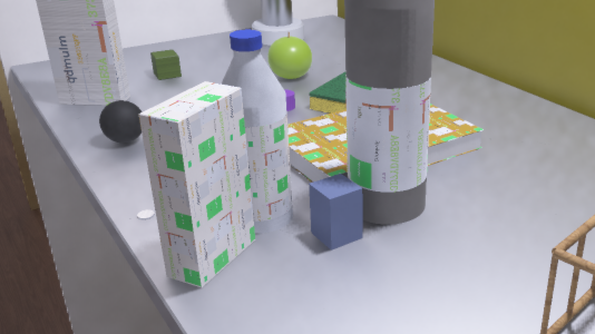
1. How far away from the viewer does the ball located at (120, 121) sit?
around 85.7 cm
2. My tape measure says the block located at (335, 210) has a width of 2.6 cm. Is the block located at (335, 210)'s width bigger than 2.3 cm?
yes
